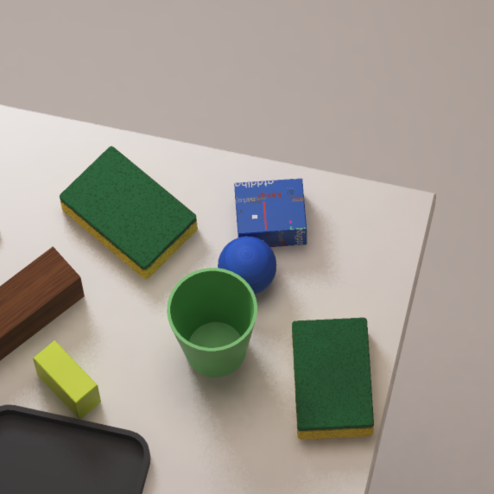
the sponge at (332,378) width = 0.2 feet
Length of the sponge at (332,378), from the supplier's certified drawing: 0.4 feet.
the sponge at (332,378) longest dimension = 0.4 feet
